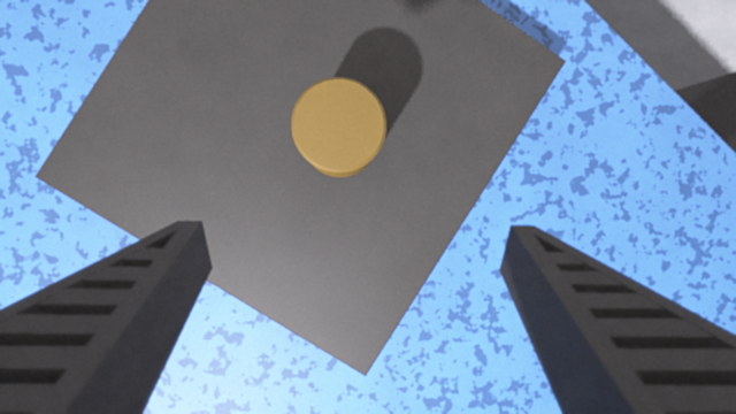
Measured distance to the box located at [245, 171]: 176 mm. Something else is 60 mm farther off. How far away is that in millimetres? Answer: 236
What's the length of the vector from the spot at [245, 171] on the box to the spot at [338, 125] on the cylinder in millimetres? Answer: 60
